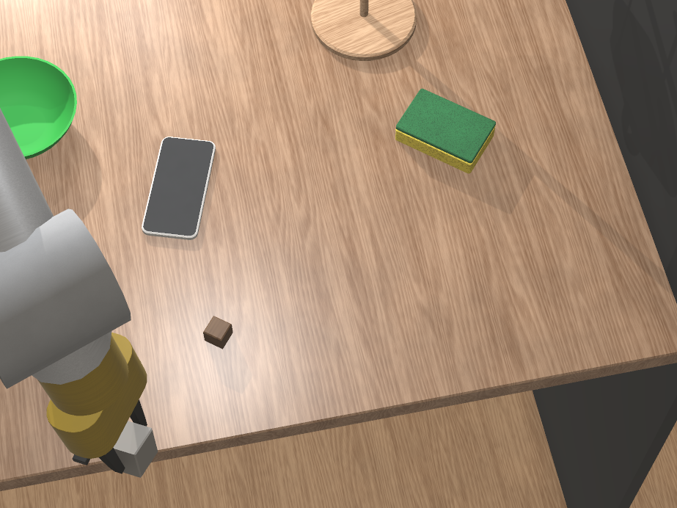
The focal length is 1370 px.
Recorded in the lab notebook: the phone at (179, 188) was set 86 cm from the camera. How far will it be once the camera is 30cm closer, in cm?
56cm
